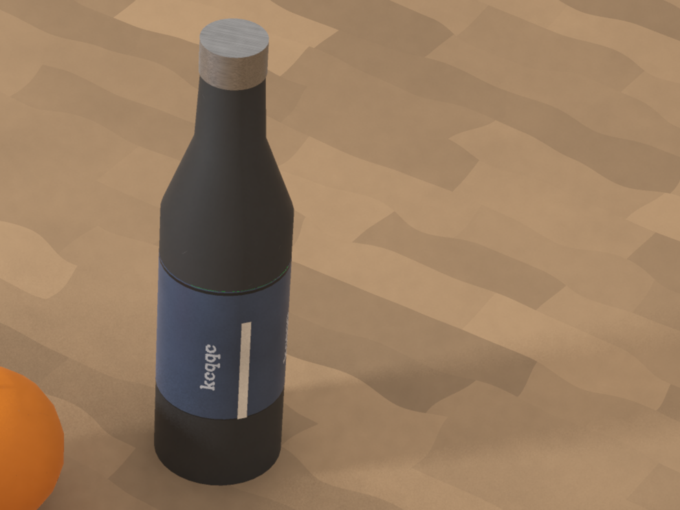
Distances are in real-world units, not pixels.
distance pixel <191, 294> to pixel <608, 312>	27 cm
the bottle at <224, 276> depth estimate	157 cm
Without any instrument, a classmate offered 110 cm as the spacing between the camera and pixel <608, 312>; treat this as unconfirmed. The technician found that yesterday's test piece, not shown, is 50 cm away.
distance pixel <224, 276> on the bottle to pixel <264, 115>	8 cm
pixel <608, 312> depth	176 cm
